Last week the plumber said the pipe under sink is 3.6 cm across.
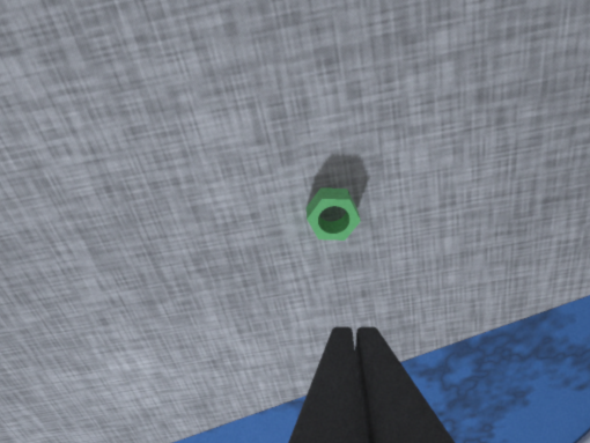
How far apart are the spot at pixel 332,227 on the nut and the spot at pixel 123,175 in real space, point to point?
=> ~7.4 cm
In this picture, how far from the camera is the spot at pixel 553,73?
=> ~13.7 cm
